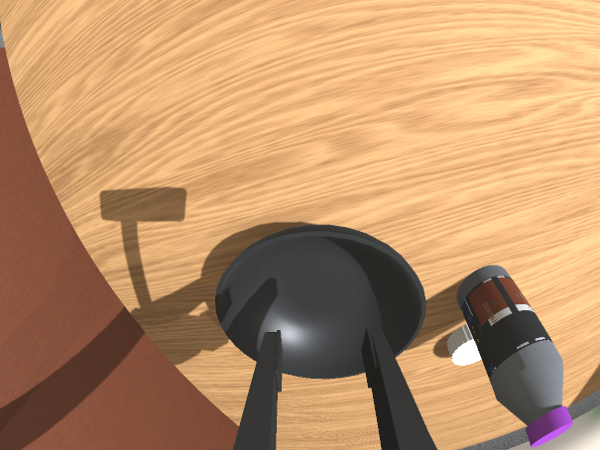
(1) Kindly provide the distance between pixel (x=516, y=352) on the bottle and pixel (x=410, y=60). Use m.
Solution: 0.193 meters
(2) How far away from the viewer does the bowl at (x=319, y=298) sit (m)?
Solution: 0.234 meters
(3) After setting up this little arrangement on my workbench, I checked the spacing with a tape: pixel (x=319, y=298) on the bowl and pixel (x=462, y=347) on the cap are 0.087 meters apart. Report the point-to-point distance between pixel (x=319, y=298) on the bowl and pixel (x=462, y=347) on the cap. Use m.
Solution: 0.087 meters
